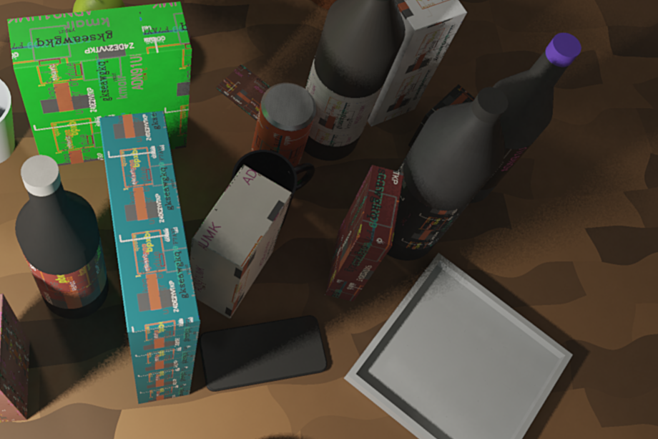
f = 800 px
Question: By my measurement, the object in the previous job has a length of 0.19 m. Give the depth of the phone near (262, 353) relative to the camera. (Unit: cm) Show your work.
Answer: Physical size ≈ 14.2 cm
Edge pixels: (202, 363), (322, 343)
Apparent size = √((322 − 202)² + (363 − 343)²) = 122 px
Distance from the camera = focal length × physical size ÷ apparent size = 800 × 14.2 ÷ 122 = 93.1 cm
